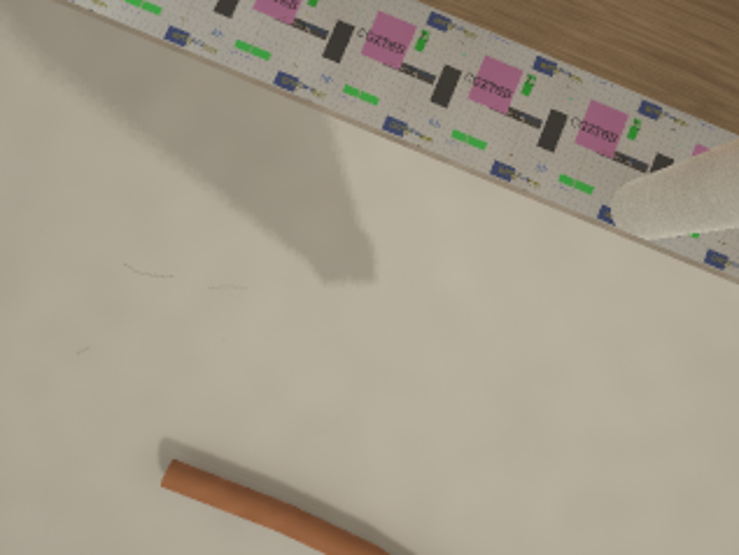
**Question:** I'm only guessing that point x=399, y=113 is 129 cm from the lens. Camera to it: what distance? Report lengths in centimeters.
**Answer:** approximately 105 cm

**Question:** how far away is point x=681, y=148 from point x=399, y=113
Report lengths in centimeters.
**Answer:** approximately 42 cm

